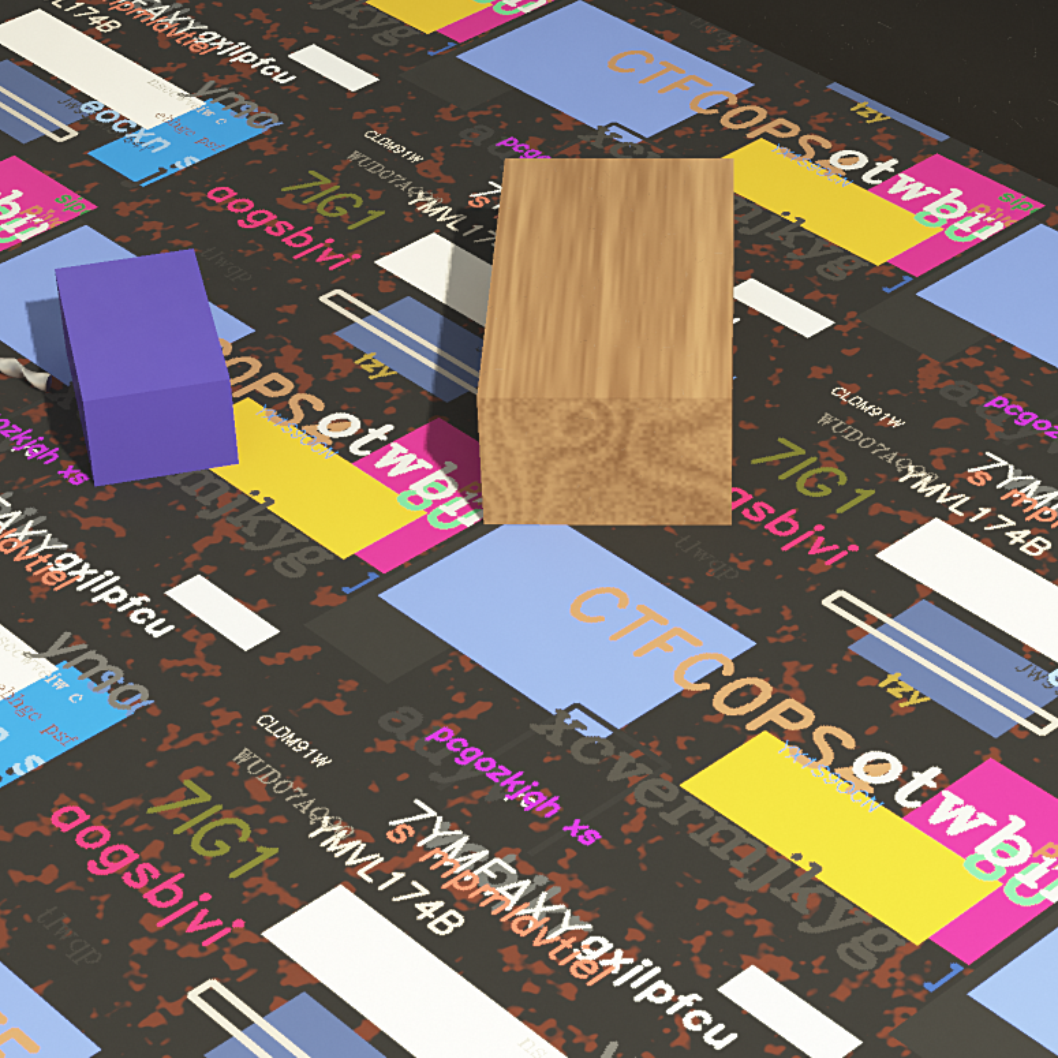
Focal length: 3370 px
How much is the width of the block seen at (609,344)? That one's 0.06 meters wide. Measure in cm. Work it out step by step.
Physical span = 6.0 cm, as given
There's nothing to calculate: the width is 6.0 cm.
